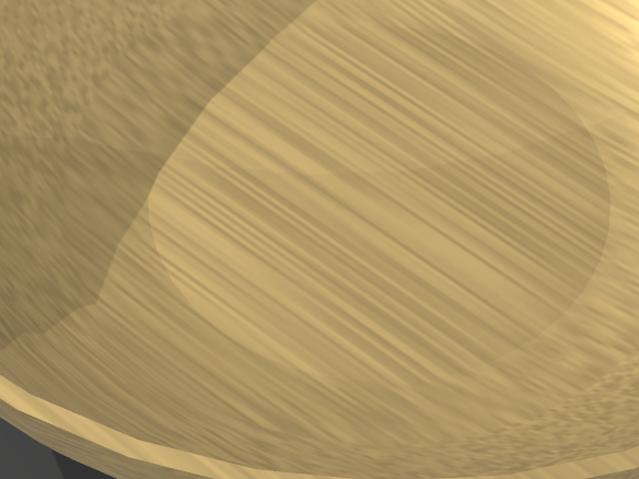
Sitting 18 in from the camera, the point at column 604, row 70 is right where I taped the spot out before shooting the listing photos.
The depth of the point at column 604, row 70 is 18 in.
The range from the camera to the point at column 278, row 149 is 17.6 in.
